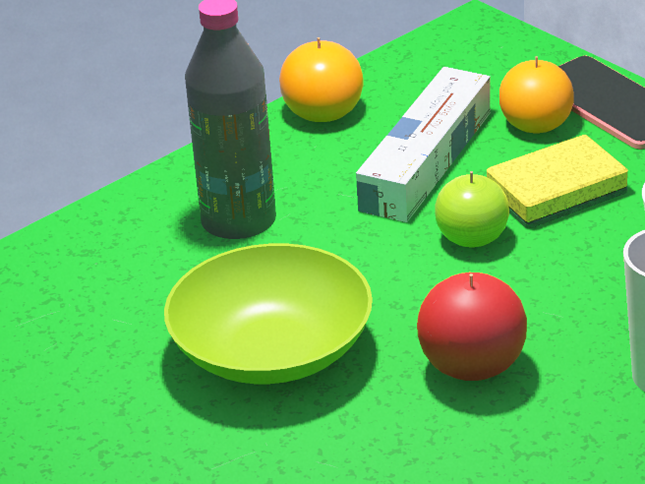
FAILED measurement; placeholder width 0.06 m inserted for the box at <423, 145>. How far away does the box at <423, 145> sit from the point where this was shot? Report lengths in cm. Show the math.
Actual size ≈ 5.8 cm
Endpoints: (397, 123), (450, 164)
Apparent size = √((450 − 397)² + (164 − 123)²) = 67 px
Focal length ≈ 1990 px
Distance = focal length × actual size ÷ apparent size = 1990 × 5.8 ÷ 67 = 172.3 cm
